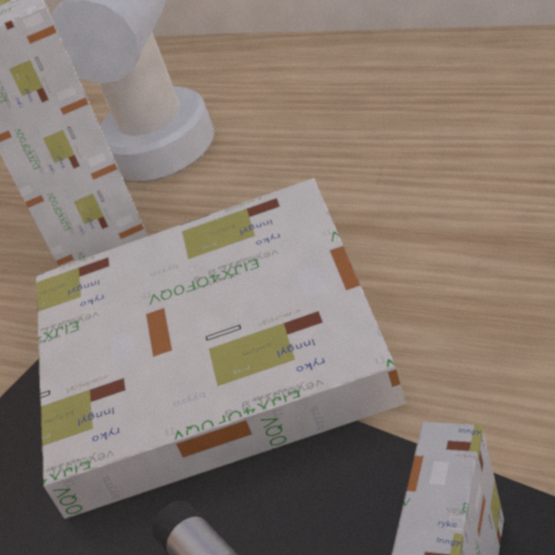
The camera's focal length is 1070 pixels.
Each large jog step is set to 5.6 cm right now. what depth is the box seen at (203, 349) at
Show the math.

Actual span ≈ 20.9 cm
Edges: (41, 399), (361, 290)
Apparent span = √((361 - 41)² + (399 - 290)²) = 338 px
Distance from the camera = focal length × actual span / apparent span = 1070 × 20.9 / 338 = 66.2 cm
